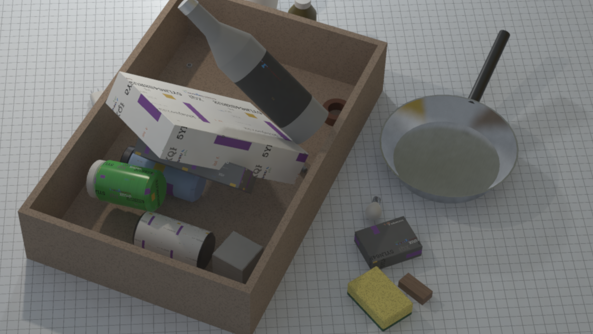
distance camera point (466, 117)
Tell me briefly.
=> Relative to the camera, point (466, 117) sits at a depth of 2.55 m.
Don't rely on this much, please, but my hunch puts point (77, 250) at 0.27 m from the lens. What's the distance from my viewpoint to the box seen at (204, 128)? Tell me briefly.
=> The z-distance from the camera to the box seen at (204, 128) is 2.24 m.
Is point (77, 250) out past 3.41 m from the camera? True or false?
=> False
